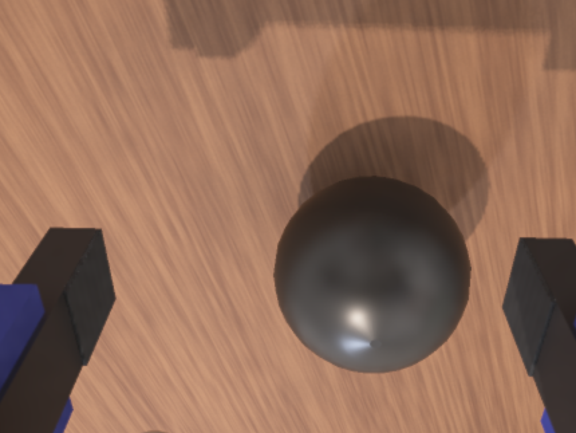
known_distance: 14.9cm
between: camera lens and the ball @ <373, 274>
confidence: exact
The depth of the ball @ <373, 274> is 14.9cm.
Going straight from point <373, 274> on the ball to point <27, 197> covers 12.7cm.
